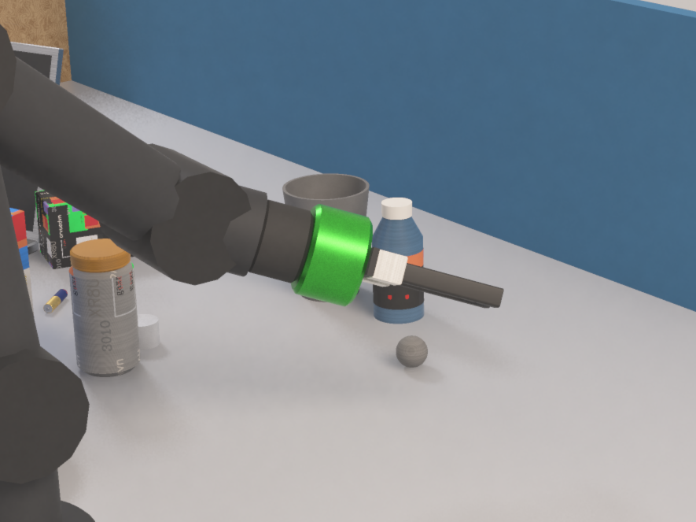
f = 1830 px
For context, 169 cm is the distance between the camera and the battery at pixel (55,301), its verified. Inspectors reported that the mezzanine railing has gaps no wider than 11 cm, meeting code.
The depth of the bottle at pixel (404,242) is 161 cm.
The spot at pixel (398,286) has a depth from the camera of 162 cm.
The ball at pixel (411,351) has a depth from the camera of 153 cm.
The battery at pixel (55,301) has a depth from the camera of 169 cm.
